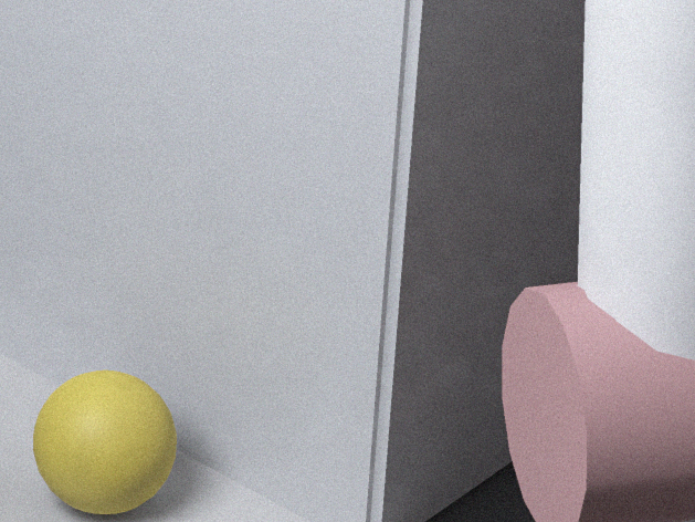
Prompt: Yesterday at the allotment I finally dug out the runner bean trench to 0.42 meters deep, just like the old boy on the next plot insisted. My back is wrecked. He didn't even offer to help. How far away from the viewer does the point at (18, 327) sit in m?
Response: 1.9 meters

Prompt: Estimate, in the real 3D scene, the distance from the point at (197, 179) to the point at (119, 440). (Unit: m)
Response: 0.12 meters

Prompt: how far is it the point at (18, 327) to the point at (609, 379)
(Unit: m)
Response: 0.45 meters

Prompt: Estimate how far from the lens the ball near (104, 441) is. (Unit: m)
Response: 1.77 meters

